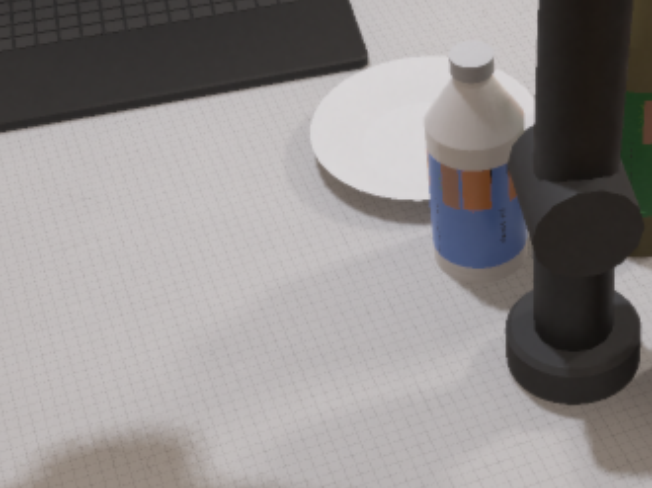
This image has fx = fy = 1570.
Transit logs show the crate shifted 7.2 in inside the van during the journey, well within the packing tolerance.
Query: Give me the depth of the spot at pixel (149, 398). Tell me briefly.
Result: 42.6 in or so.
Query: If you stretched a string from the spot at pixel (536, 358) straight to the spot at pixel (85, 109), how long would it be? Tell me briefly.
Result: My estimate is 18.8 in.
